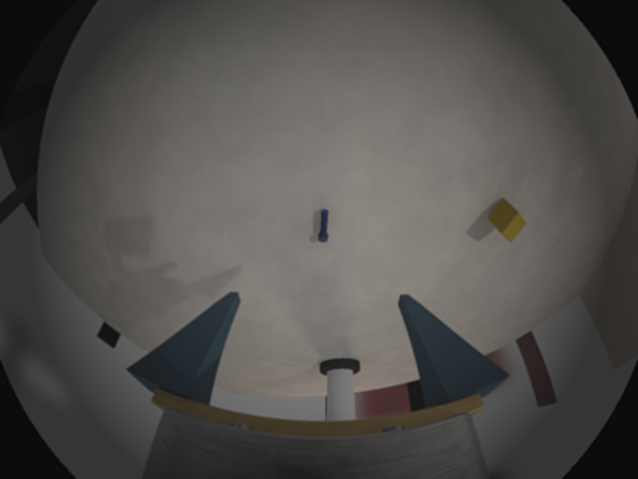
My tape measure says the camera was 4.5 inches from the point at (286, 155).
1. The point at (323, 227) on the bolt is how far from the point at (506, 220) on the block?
5.5 inches.
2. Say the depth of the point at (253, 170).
4.7 inches.
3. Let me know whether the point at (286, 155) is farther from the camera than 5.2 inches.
No.
